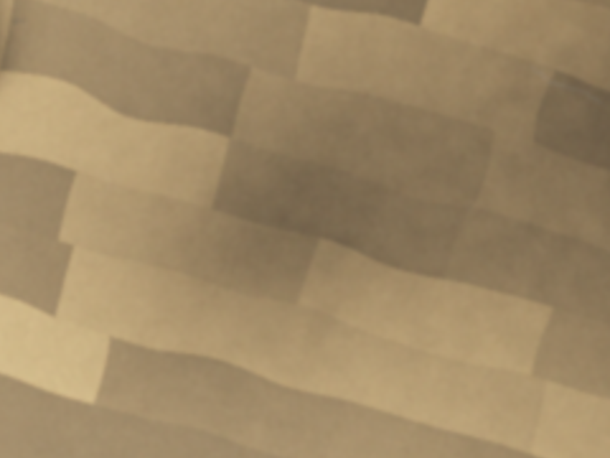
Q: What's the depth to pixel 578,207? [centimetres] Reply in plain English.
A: It's about 13.9 cm away.
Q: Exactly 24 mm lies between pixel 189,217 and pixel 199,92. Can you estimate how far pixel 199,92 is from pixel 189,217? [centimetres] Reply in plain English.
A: 2.4 cm
